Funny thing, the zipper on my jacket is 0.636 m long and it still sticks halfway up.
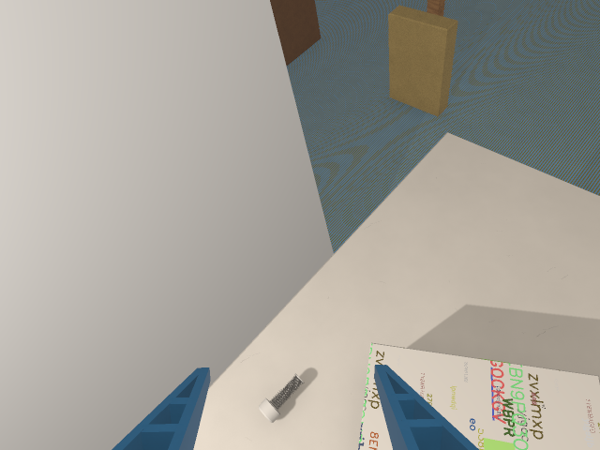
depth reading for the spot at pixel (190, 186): 0.651 m.
